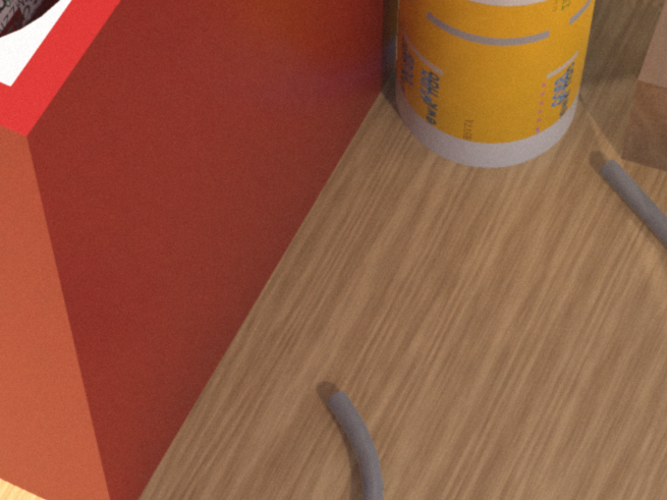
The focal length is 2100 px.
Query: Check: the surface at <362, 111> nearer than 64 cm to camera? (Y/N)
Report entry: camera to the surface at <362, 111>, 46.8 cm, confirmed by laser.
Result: Y
